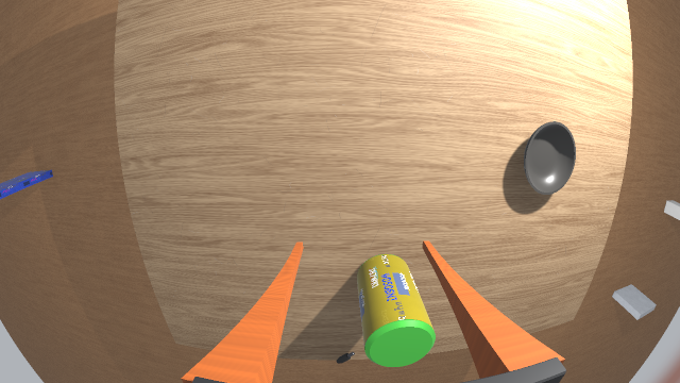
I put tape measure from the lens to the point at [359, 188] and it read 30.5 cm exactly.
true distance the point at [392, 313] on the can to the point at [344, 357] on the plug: 20.9 cm
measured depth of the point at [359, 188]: 30.5 cm
